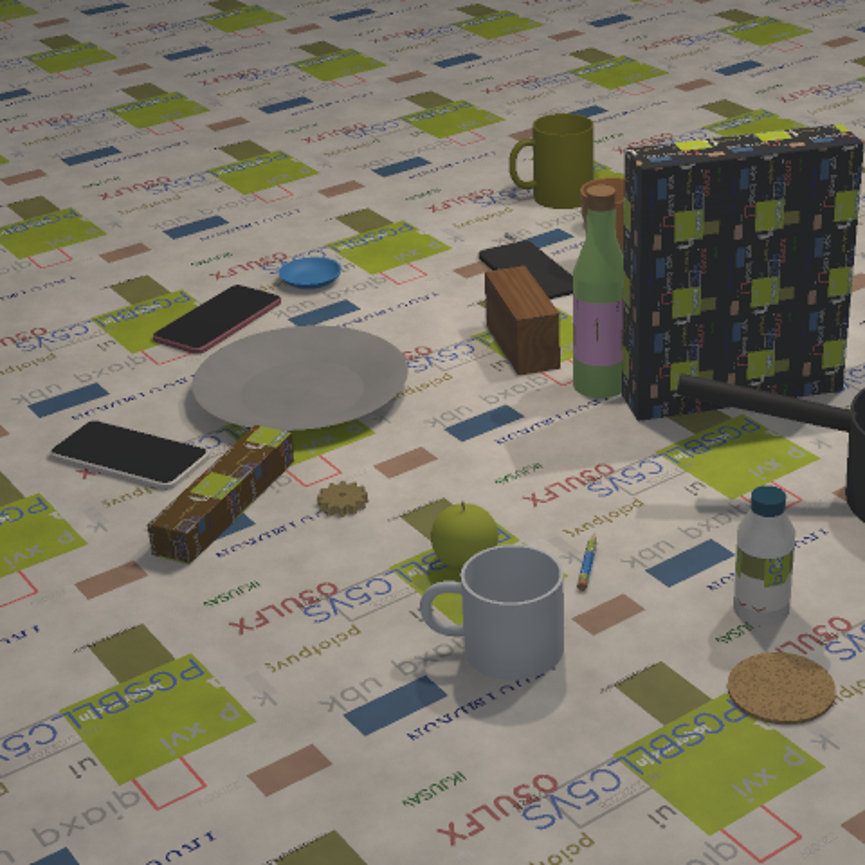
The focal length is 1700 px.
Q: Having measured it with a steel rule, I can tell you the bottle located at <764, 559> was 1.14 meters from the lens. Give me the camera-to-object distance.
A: 1.14 meters
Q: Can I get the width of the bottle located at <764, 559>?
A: 0.04 meters
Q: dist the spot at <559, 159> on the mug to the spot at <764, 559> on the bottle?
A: 0.73 meters
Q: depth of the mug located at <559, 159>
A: 1.75 meters
